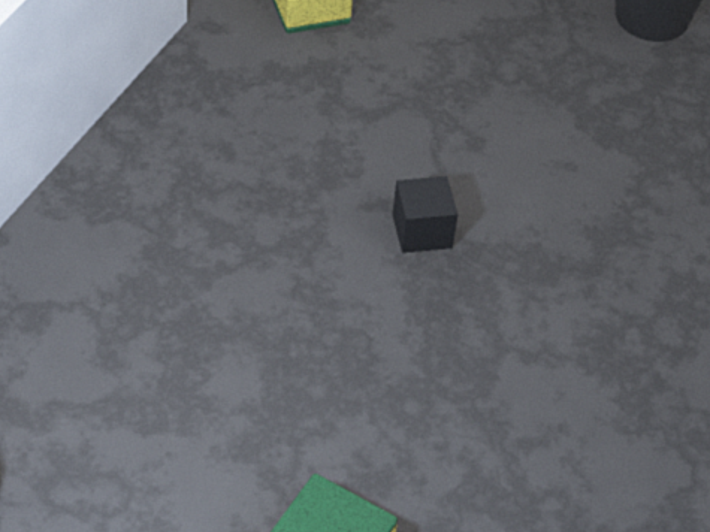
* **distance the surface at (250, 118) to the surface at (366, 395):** 0.28m
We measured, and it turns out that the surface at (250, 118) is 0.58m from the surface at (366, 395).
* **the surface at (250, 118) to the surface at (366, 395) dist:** 0.58m
